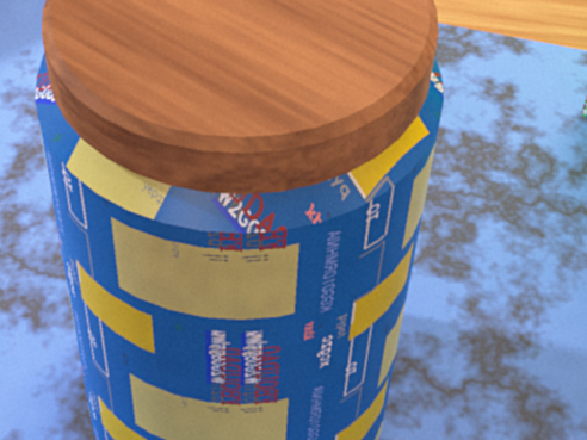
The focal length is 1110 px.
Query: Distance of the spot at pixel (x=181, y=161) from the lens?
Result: ~19.9 centimetres
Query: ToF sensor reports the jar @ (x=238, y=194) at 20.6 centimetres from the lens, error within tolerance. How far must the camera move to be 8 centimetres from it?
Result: 12.6 centimetres
